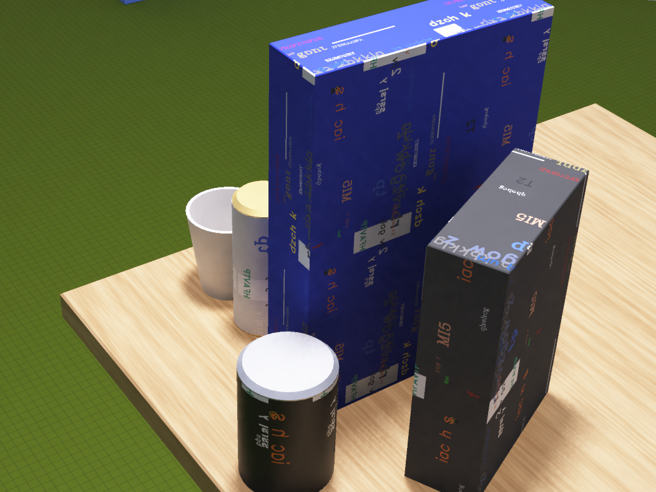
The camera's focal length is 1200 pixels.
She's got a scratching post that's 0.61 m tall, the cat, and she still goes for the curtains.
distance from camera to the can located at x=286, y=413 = 0.842 m
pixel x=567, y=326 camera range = 1.08 m
